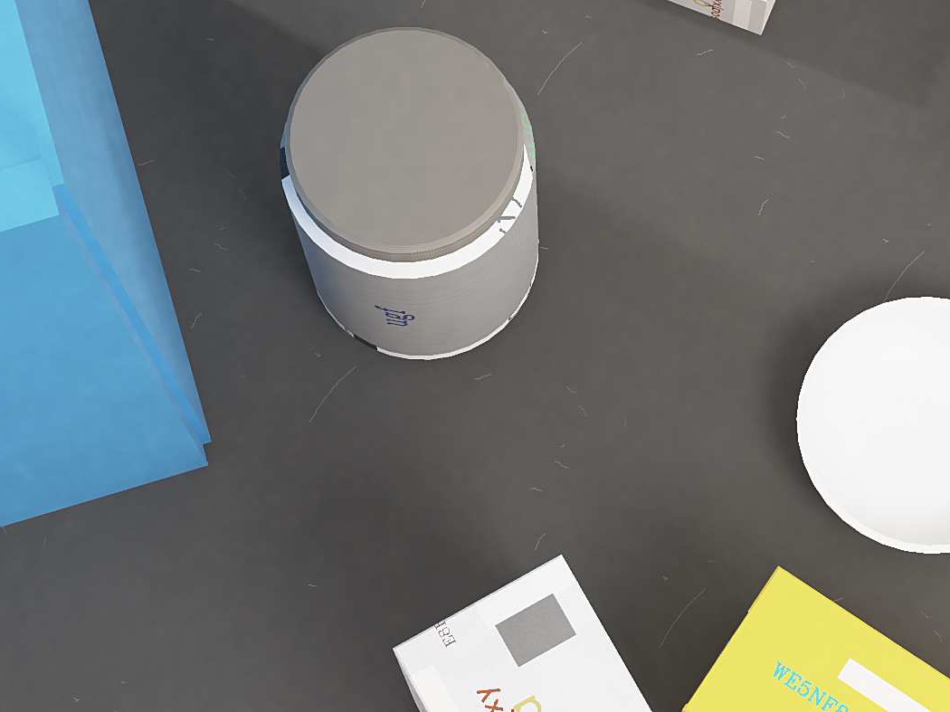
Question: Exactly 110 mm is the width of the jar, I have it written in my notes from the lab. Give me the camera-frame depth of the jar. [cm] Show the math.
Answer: True span = 11.0 cm (from the question)
Edge pixels: (298, 230), (533, 154)
Apparent span = sqrt((533 - 298)^2 + (230 - 154)^2) = 247 px
Focal length: about 2700 px
Depth = focal length * true span / apparent span = 2700 * 11.0 / 247 = 120.2 cm
